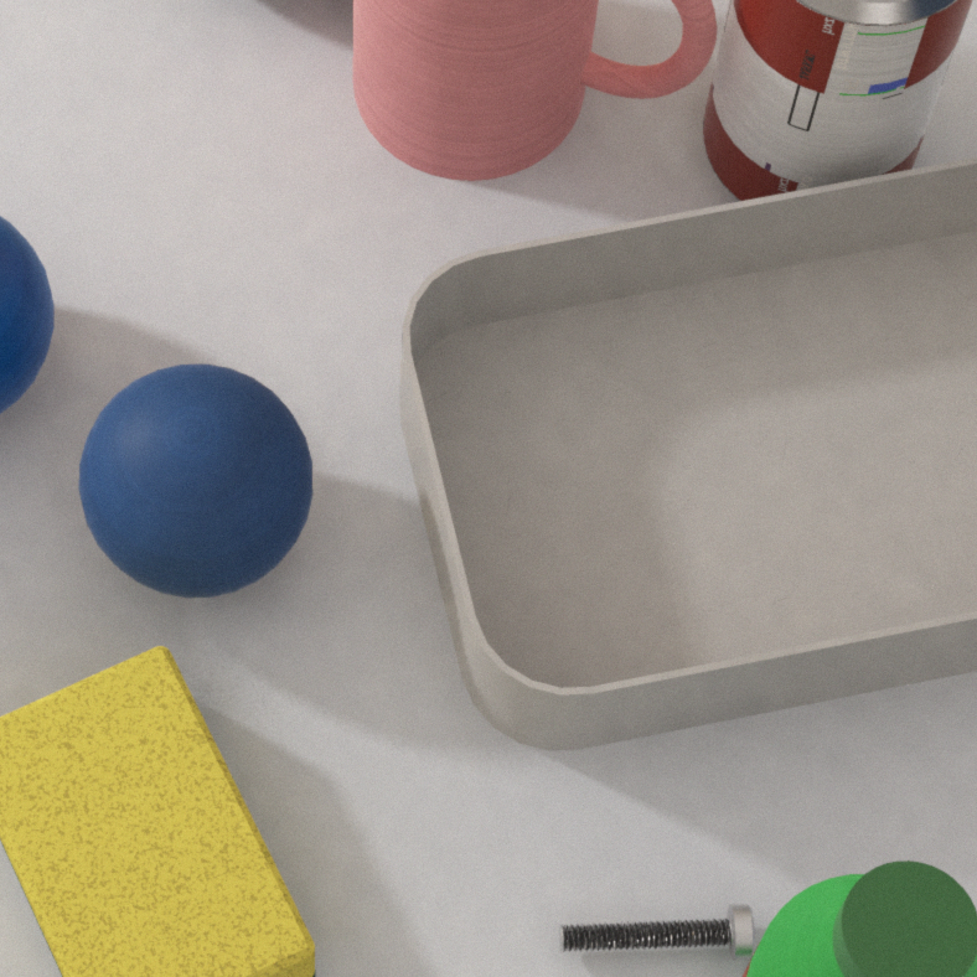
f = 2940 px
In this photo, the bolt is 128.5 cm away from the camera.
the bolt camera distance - 128.5 cm.
